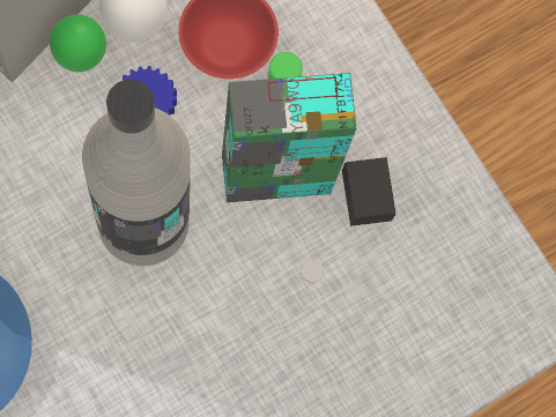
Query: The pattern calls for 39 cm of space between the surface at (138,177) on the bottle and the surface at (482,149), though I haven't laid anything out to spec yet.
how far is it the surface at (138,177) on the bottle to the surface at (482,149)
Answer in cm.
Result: 118.4 cm
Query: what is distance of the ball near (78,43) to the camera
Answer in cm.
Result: 114.7 cm
